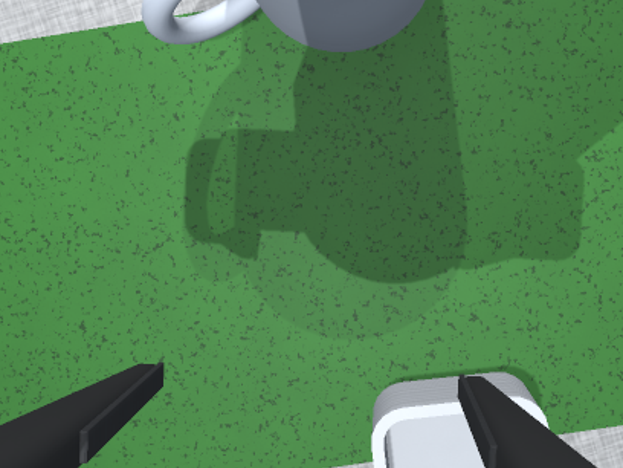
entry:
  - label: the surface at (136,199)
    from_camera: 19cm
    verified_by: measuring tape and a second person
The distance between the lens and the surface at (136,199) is 19cm.
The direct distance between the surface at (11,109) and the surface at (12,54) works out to 2cm.
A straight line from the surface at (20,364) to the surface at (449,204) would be 16cm long.
